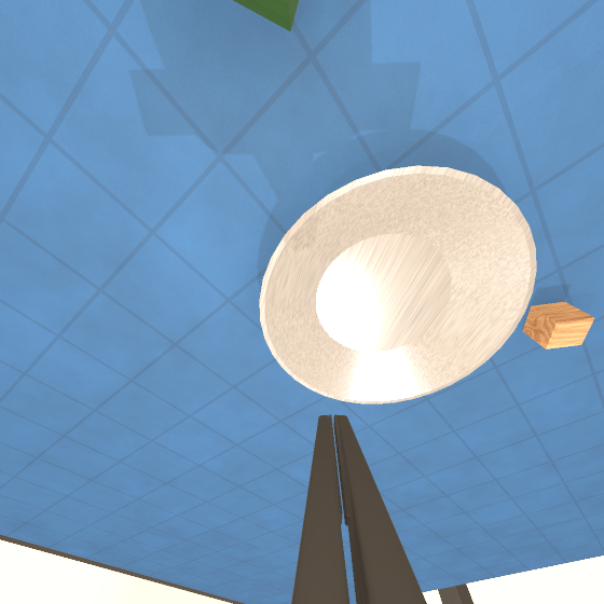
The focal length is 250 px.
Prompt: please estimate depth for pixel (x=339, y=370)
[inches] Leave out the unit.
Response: 7.2

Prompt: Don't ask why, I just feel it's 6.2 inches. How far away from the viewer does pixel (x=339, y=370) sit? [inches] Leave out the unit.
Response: 7.2

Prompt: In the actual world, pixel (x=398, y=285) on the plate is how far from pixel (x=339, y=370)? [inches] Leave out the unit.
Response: 2.9

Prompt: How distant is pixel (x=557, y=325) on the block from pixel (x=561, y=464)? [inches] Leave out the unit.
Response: 9.3

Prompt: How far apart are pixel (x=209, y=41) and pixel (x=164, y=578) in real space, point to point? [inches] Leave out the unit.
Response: 29.6

